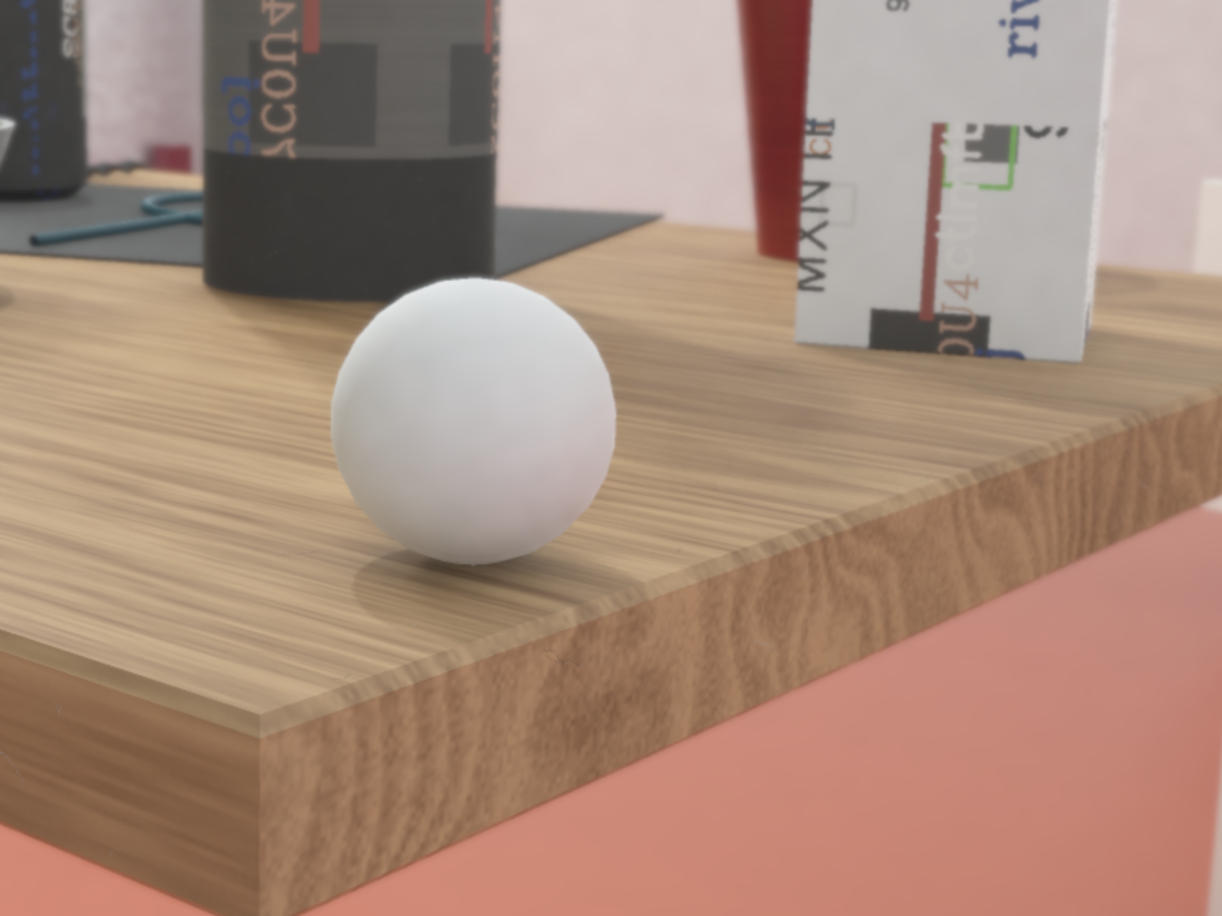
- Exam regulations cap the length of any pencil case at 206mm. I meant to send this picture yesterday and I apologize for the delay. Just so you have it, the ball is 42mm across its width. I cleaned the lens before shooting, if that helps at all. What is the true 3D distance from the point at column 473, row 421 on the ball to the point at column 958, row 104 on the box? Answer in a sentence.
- A string stretched from the point at column 473, row 421 on the ball to the point at column 958, row 104 on the box would measure 259mm.
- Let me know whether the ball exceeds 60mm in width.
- No.
